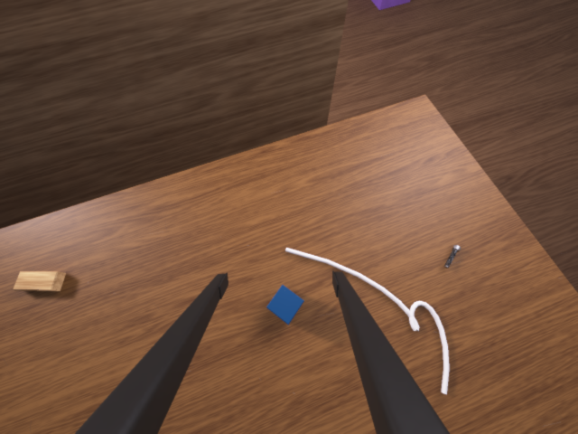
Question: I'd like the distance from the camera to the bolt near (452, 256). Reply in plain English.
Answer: Relative to the camera, the bolt near (452, 256) sits at a depth of 28.2 cm.

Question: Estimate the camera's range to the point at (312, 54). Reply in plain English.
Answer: The distance between the lens and the point at (312, 54) is 58 cm.

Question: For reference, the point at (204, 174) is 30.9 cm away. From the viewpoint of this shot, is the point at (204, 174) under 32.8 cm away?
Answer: Yes.

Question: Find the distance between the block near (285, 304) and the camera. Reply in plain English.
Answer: The distance from the camera to the block near (285, 304) is 22.7 cm.

